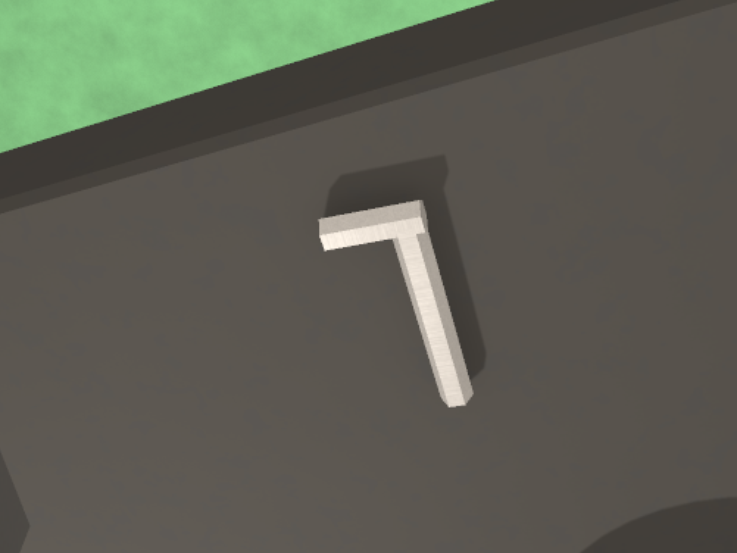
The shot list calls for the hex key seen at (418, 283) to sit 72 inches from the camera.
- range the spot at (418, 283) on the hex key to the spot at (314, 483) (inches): 2.6
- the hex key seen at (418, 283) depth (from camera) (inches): 6.3
